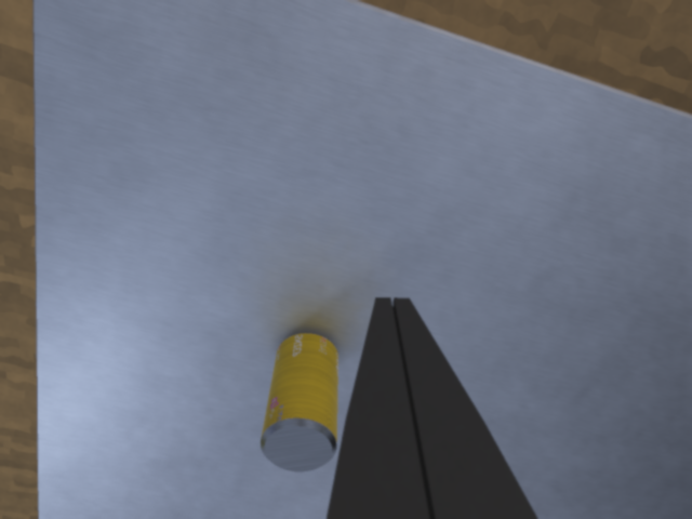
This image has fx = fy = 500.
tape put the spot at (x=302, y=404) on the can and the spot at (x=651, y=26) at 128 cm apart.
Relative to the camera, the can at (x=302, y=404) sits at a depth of 43 cm.
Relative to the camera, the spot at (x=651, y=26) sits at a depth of 119 cm.
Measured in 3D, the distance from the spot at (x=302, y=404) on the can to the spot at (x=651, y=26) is 128 cm.
